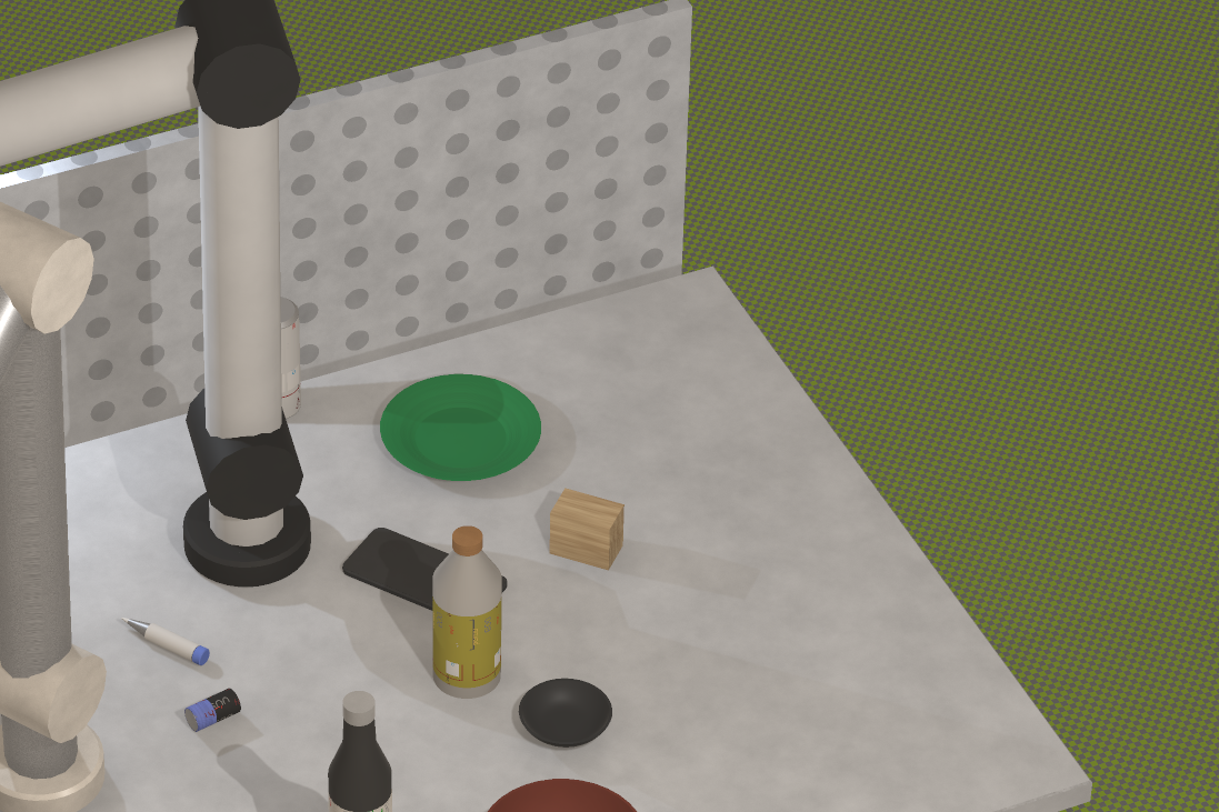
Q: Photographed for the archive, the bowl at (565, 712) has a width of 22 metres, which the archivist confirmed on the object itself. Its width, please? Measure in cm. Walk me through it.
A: 22 metres can't be right, so I'll go by the picture.
Distance from the camera ≈ 514.6 cm
Endpoints: (519, 713), (611, 713)
Size in the image = 611 − 519 = 92 px
Focal length ≈ 5210 px
True size = distance from the camera × size in the image ÷ focal length = 514.6 × 92 ÷ 5210 = 9.1 cm
